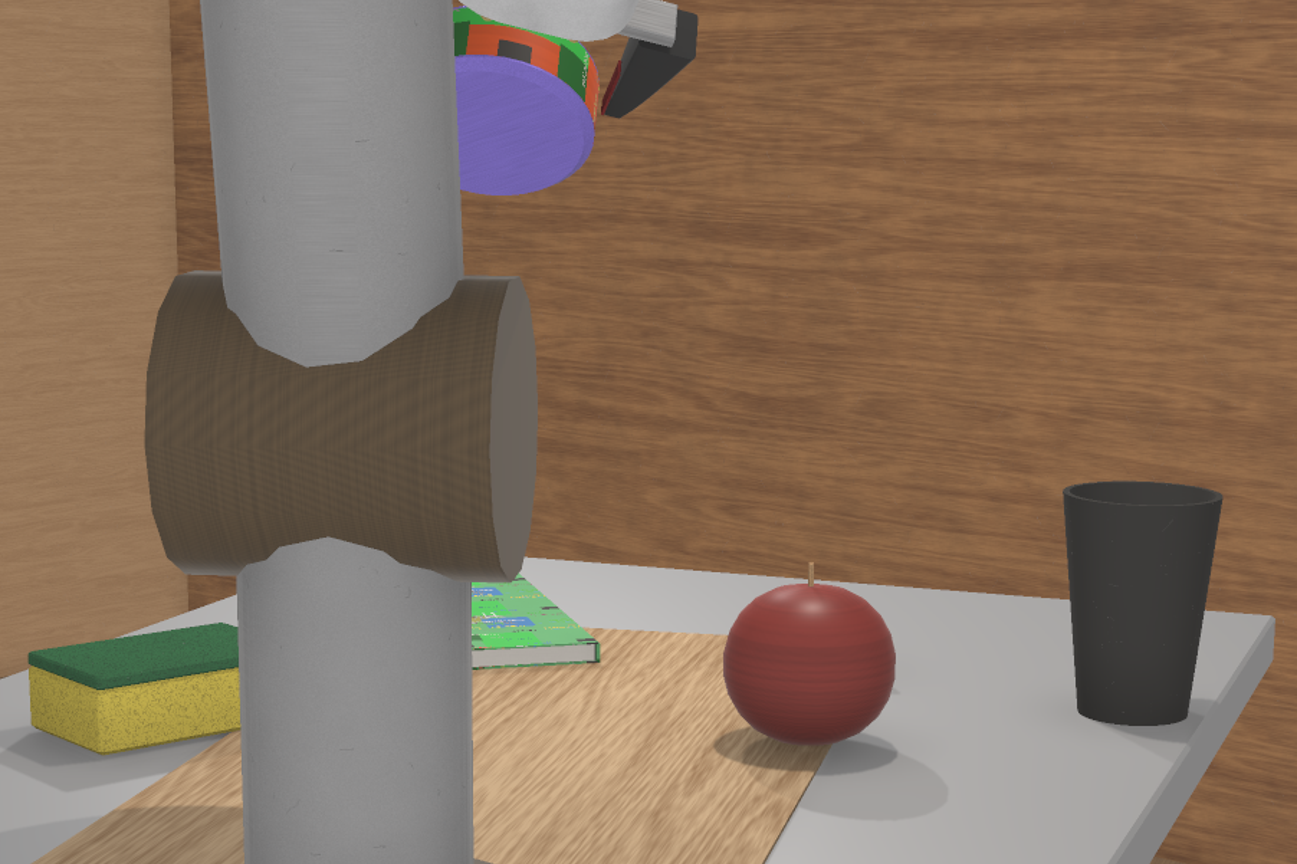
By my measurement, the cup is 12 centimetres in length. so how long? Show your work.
Physical span ≈ 12.0 cm (as stated)
There's nothing to calculate: the length is 12.0 cm.
